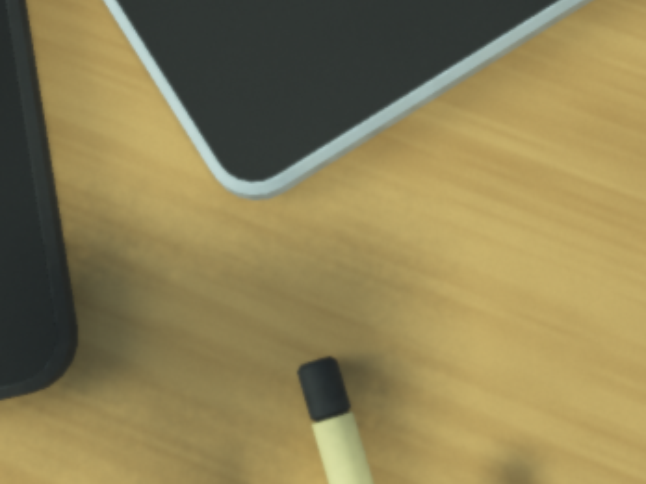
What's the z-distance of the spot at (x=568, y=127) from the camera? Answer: Roughly 0.173 meters from the viewpoint.
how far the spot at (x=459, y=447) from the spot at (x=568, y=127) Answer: It comes to 0.066 meters.
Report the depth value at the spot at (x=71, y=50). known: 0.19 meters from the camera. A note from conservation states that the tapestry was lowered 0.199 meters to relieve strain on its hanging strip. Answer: That's 0.19 meters.
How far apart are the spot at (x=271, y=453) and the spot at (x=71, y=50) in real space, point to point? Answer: It comes to 0.095 meters.
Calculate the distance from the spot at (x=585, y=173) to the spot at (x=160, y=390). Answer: 0.097 meters
